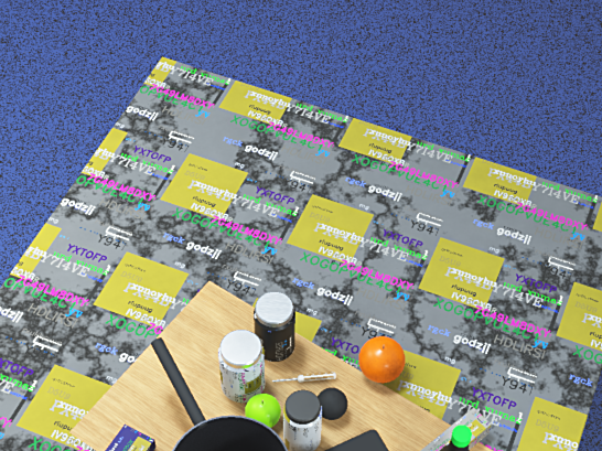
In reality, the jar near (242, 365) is 7 centimeters wide.
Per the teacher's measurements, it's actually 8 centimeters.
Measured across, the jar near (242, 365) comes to 8 centimeters.
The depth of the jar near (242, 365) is 211 centimeters.
